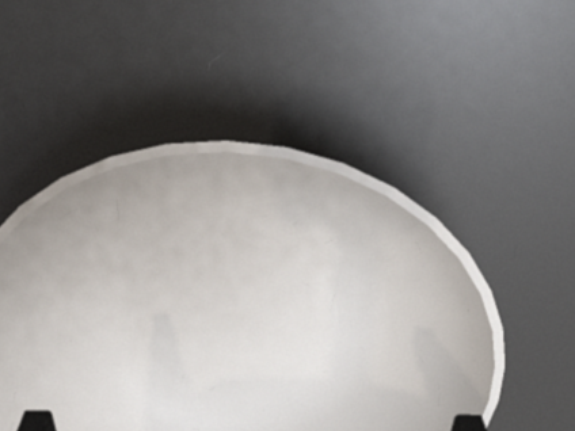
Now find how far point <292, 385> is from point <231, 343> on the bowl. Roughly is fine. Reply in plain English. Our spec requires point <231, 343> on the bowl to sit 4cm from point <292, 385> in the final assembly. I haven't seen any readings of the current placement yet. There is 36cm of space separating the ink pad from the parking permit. Close to 3cm.
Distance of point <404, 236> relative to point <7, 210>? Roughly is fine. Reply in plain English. About 14cm, straight-line.
